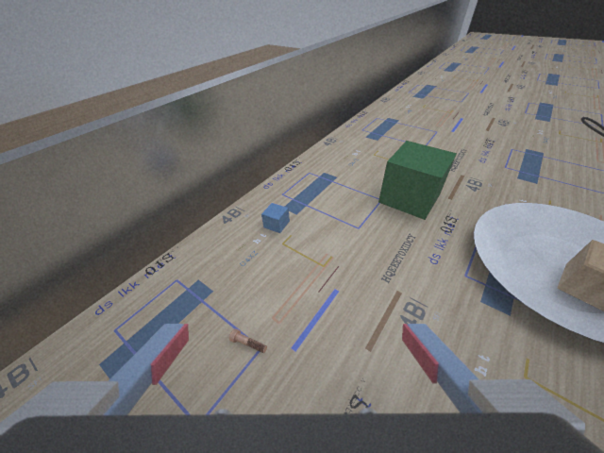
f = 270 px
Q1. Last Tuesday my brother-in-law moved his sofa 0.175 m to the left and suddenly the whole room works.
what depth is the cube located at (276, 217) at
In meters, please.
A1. 0.275

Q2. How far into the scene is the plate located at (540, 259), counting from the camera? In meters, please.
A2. 0.247

